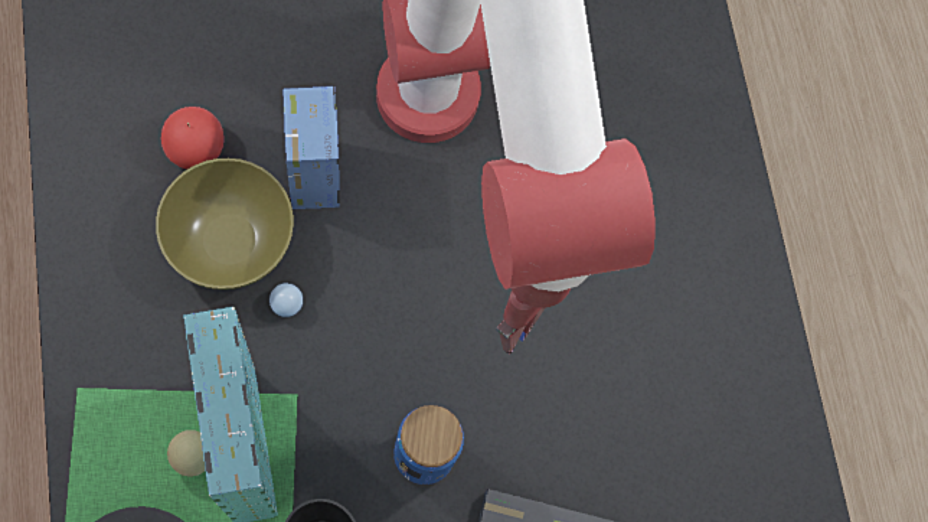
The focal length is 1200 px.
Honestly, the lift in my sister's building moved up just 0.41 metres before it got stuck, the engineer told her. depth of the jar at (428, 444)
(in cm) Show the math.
Physical span: about 7.1 cm
Endpoints: (399, 430), (456, 459)
Apparent span = sqrt((456 - 399)^2 + (459 - 430)^2) = 64 px
Distance = focal length * physical span / apparent span = 1200 * 7.1 / 64 = 133.1 cm
